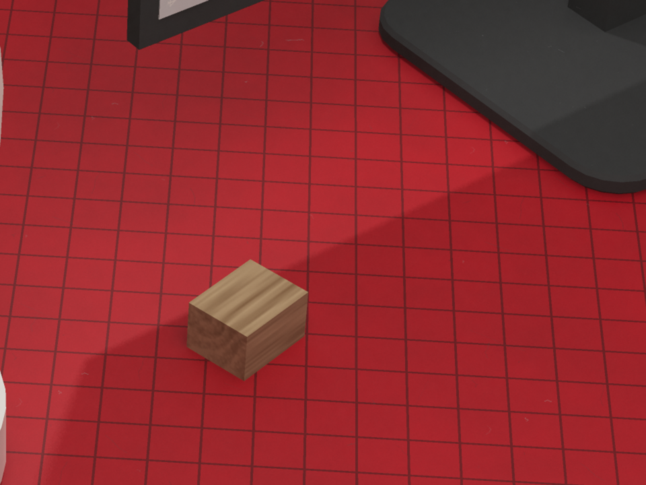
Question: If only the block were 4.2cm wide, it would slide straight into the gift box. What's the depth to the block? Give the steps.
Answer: True size ≈ 4.7 cm
Edge pixels: (200, 354), (293, 284)
Apparent size = √((293 − 200)² + (354 − 284)²) = 116 px
Focal length ≈ 2830 px
Distance = focal length × true size / apparent size = 2830 × 4.7 / 116 = 114.7 cm
